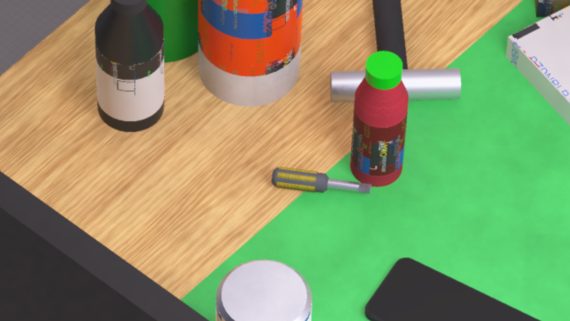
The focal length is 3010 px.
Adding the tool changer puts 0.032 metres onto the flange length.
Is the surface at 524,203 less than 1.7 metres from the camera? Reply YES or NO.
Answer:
NO.
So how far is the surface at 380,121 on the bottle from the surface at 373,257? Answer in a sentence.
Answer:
Between the surface at 380,121 on the bottle and the surface at 373,257, the distance is 0.1 metres.
